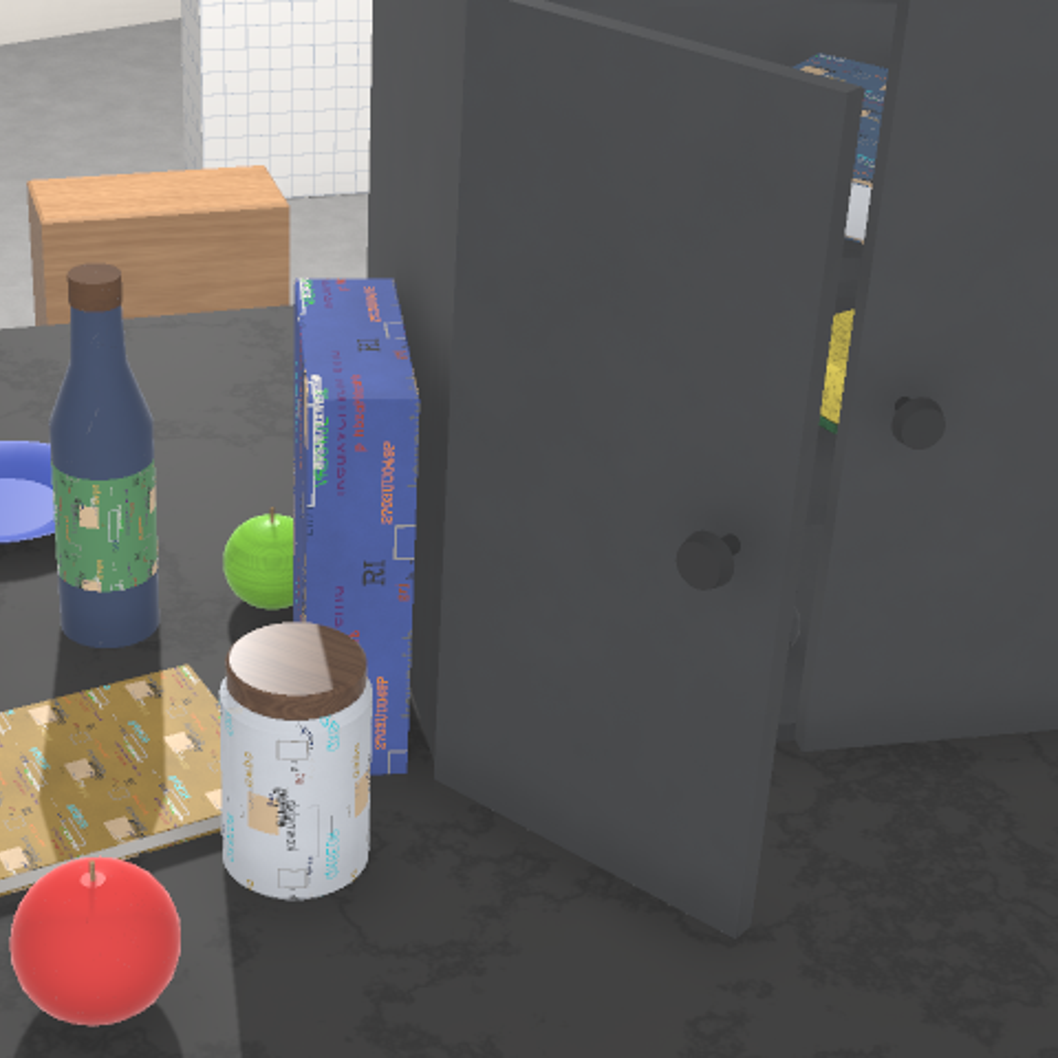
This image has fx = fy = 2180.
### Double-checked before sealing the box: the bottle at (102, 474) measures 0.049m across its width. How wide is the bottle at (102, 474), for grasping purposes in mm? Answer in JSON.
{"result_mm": 49}

